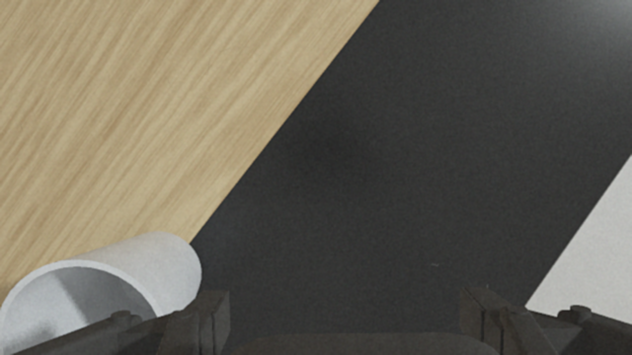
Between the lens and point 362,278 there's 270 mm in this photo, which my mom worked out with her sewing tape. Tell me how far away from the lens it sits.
270 mm
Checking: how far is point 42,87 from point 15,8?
44 mm
